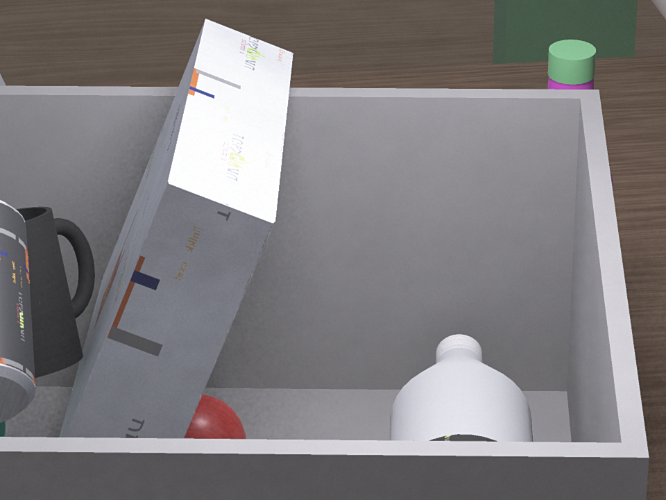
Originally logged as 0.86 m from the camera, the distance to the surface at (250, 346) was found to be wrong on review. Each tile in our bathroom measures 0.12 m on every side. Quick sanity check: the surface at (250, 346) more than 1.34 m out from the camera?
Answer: yes
